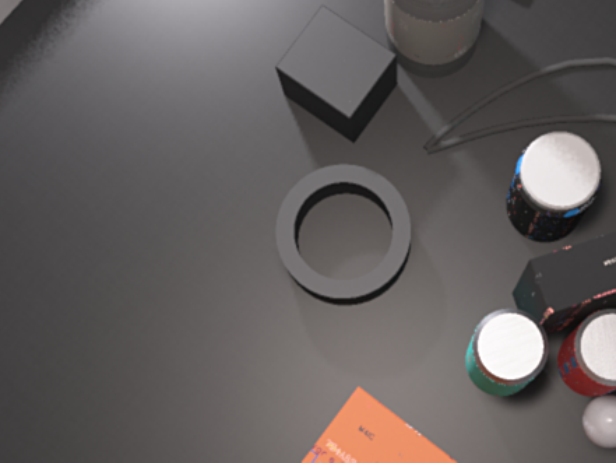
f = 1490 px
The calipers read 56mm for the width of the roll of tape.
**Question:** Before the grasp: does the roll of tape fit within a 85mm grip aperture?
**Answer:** Yes

